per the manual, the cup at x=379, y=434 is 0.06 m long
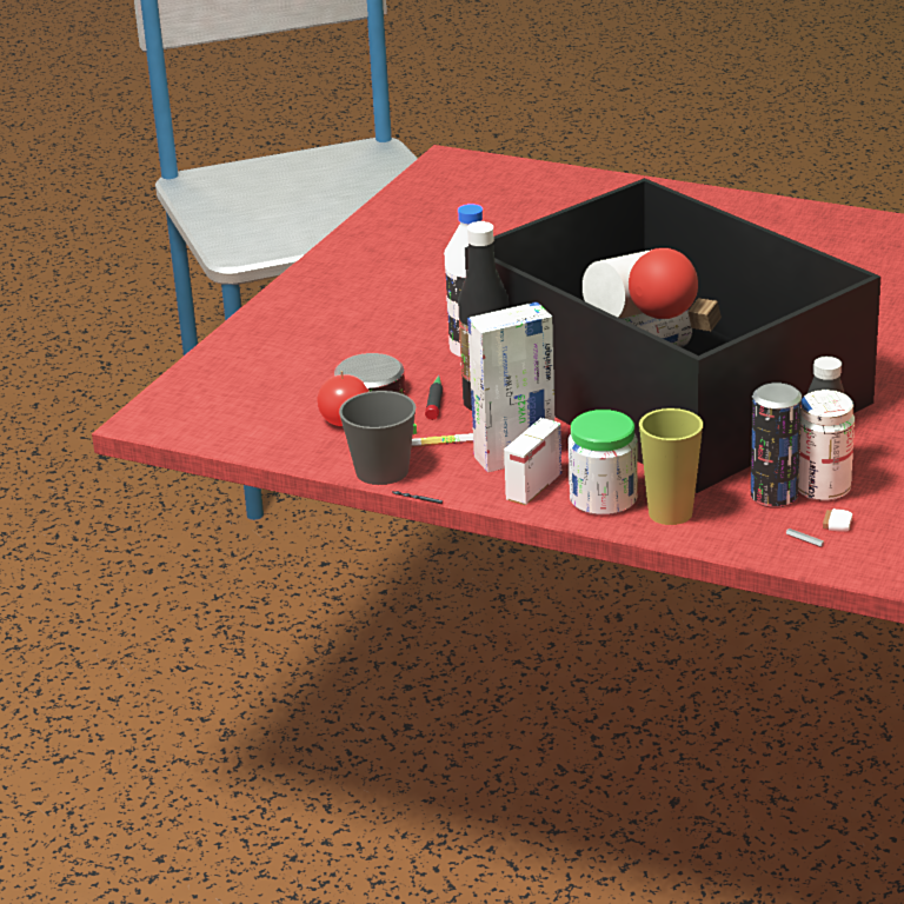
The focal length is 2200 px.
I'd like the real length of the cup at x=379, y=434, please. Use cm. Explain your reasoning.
True size = 6.0 cm (from the question)
Answer: 6.0 cm
